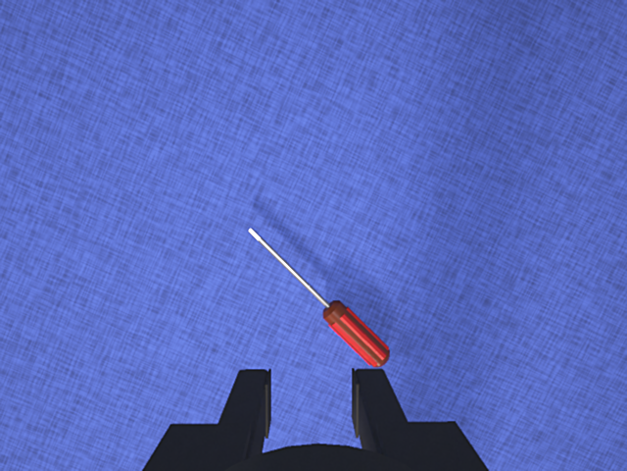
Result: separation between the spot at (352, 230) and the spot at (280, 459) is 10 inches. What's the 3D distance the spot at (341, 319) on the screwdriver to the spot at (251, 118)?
6.2 inches
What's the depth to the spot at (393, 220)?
12.6 inches
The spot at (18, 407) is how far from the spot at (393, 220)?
12.5 inches
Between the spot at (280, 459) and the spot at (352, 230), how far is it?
10 inches
